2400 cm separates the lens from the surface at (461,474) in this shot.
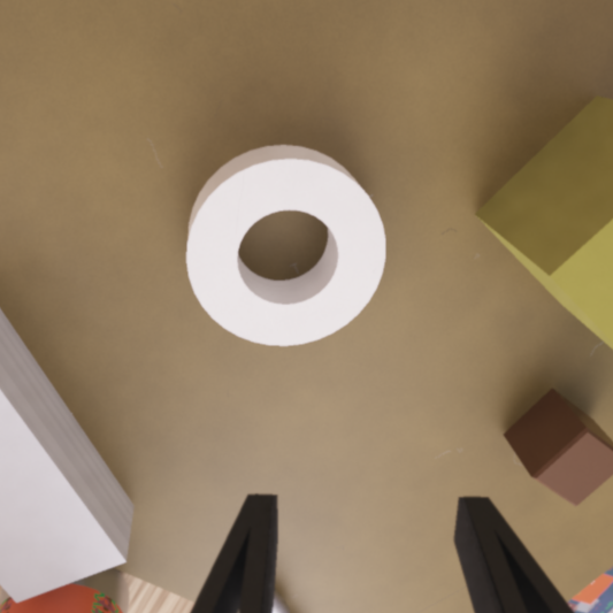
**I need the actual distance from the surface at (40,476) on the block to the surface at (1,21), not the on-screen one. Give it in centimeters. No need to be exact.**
approx. 14 cm

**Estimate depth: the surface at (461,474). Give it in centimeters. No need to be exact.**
Roughly 27 cm. The 2400 cm figure must have the wrong number or unit.

